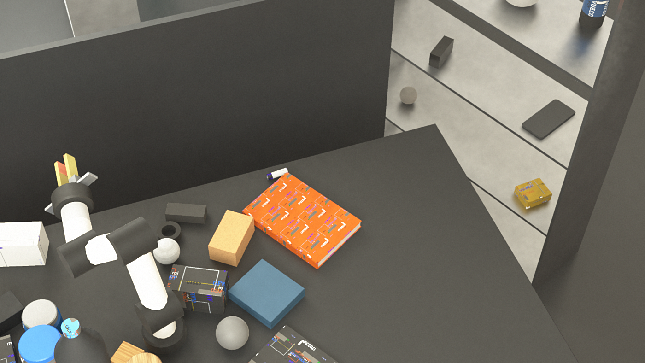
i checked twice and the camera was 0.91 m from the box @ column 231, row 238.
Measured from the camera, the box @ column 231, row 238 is 0.91 m away.
